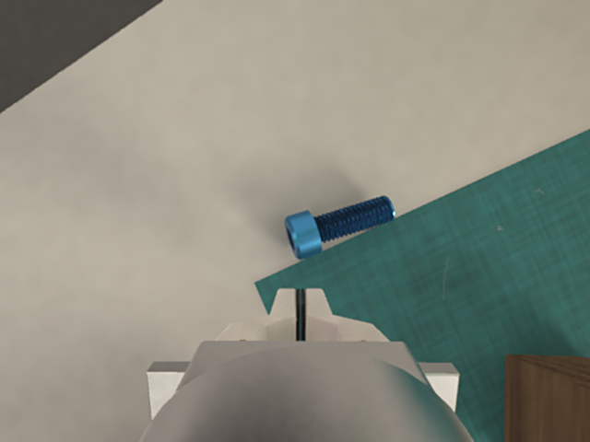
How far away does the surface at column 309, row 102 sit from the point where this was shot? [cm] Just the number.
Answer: 19.4
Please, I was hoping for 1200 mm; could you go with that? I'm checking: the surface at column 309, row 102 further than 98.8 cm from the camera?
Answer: No.
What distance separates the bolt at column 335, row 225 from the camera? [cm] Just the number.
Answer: 17.2
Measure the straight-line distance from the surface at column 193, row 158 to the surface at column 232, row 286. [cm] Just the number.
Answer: 7.5
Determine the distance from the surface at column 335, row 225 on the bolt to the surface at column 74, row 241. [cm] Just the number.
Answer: 13.8
